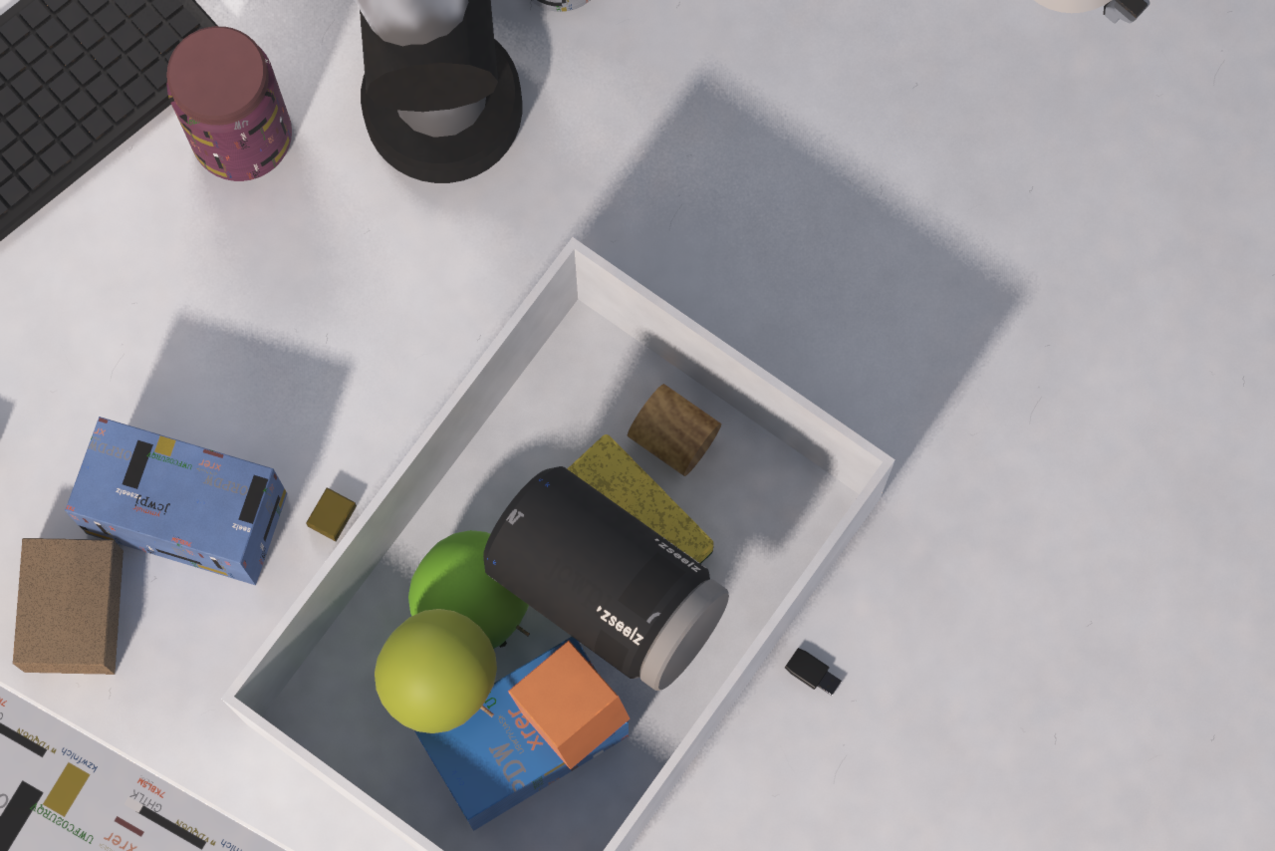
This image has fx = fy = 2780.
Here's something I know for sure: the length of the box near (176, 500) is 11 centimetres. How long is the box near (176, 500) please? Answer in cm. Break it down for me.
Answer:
Real size = 11.0 cm (from the question)
Answer: 11.0 cm
